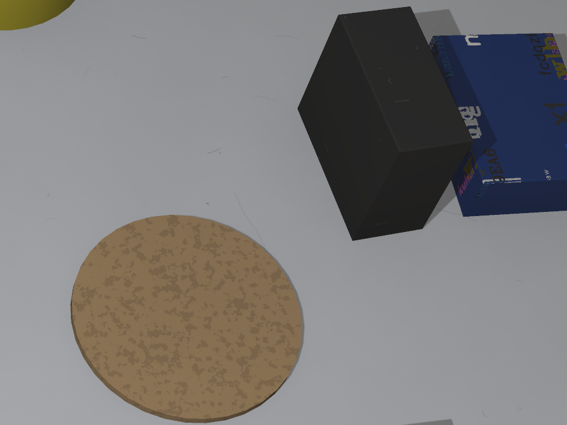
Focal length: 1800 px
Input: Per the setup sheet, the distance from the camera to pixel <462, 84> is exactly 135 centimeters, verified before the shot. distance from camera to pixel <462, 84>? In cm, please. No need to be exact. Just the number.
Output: 135
